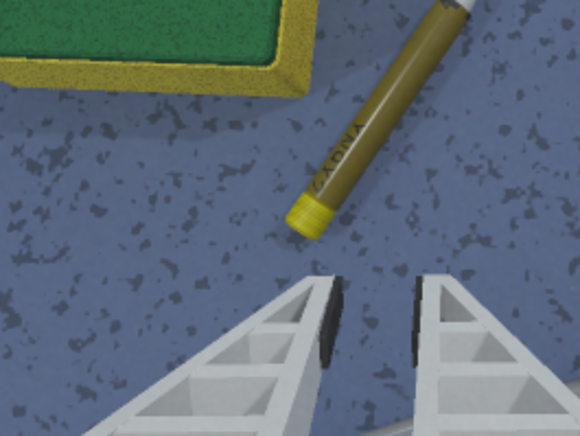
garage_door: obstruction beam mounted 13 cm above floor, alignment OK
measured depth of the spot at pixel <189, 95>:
26 cm
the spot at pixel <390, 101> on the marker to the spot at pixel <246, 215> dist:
6 cm
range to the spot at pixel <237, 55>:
21 cm
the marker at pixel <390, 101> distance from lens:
23 cm
